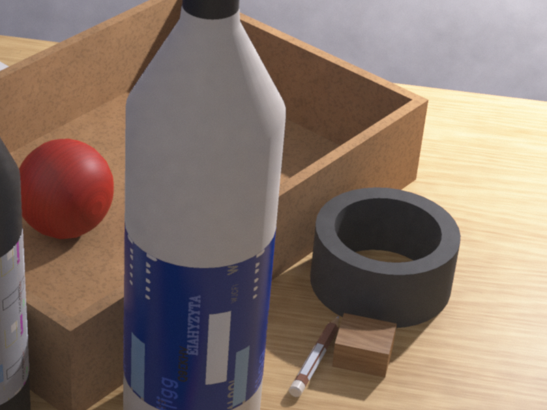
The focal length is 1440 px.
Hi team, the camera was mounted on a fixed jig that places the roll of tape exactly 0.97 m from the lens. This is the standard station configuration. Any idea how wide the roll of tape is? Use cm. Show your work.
Distance from the camera ~ 97.0 cm (given)
Edge pixels: (314, 243), (455, 269)
Apparent size = sqrt((455 - 314)**2 + (269 - 243)**2) = 143 px
True size = distance from the camera * apparent size / focal length = 97.0 * 143 / 1440 = 9.6 cm
